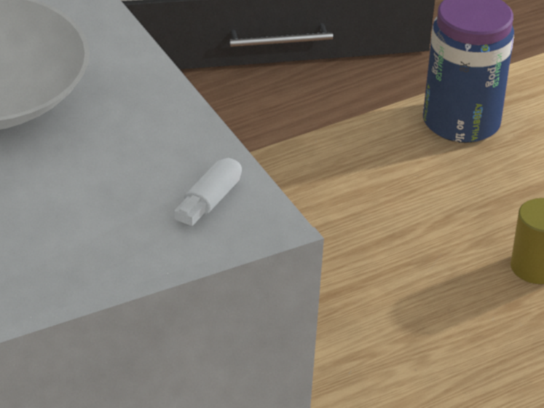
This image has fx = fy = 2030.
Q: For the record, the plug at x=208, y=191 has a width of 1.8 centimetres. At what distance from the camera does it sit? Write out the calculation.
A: Physical span = 1.8 cm (as stated)
Edges: (197, 182), (218, 202)
Span in the image = sqrt((218 - 197)^2 + (202 - 182)^2) = 29 px
Depth = focal length * physical span / span in the image = 2030 * 1.8 / 29 = 126.0 cm
